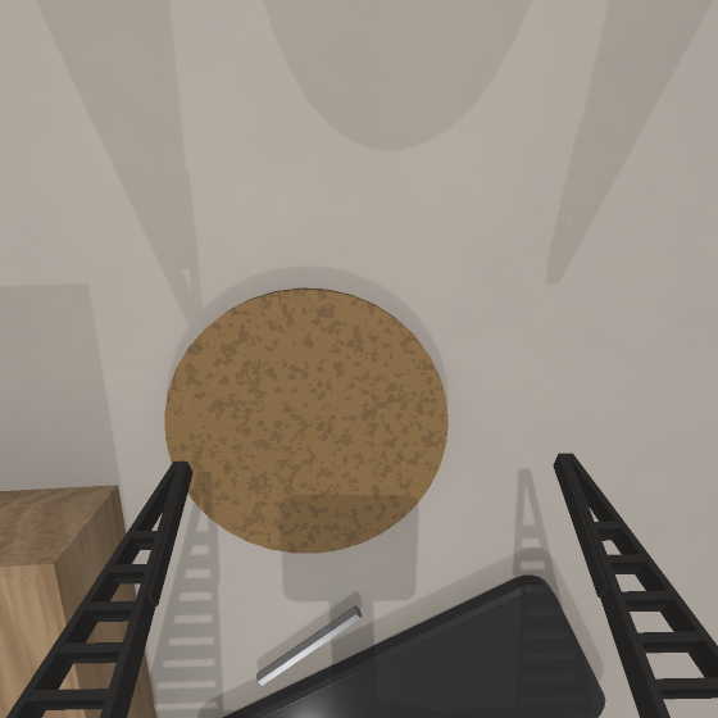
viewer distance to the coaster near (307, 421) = 15.9cm
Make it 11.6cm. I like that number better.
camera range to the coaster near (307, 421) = 15.9cm
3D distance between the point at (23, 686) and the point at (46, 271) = 14.9cm
